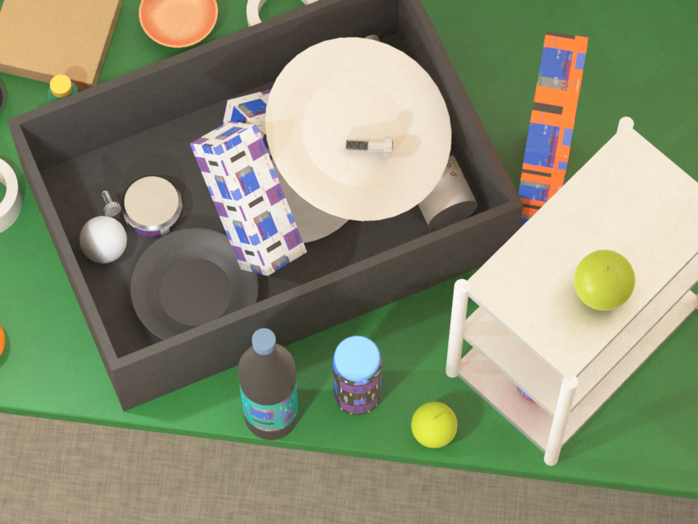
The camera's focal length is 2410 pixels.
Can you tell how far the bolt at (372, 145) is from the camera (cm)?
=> 334 cm
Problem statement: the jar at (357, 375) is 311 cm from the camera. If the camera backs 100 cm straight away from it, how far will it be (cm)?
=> 411 cm
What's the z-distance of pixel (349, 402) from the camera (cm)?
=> 319 cm
